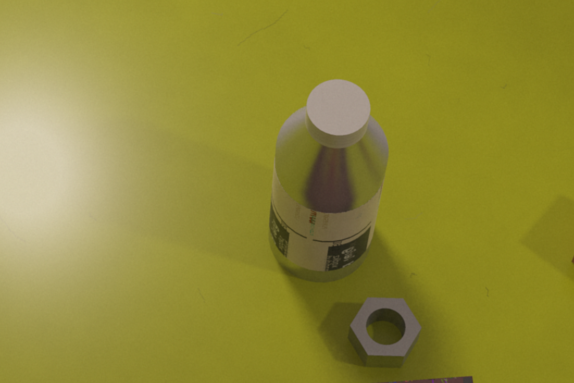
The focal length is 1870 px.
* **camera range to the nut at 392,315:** 97.6 cm
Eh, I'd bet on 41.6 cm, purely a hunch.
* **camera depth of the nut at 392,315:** 97.6 cm
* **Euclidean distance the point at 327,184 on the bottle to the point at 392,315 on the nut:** 10.8 cm
